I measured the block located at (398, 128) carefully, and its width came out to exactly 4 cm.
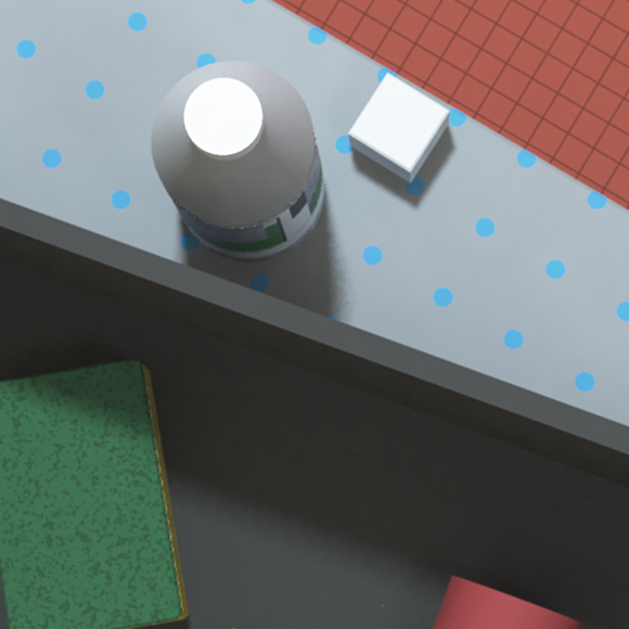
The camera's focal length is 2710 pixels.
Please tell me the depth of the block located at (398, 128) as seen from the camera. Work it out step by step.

Physical span = 4.0 cm (your figure)
Edge pixels: (365, 106), (432, 149)
Apparent span = sqrt((432 - 365)^2 + (149 - 106)^2) = 80 px
Depth = focal length * physical span / apparent span = 2710 * 4.0 / 80 = 135.5 cm
